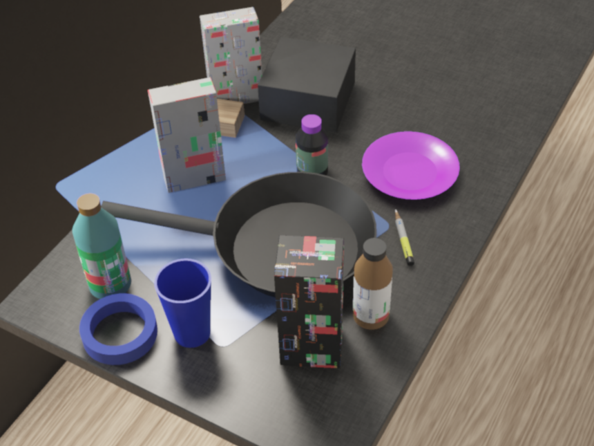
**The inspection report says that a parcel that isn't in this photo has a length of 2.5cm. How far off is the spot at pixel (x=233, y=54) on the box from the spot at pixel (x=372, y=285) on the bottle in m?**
Roughly 0.52 m

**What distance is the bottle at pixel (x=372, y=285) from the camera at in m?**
Roughly 1.24 m

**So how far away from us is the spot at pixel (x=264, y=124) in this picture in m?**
Roughly 1.61 m

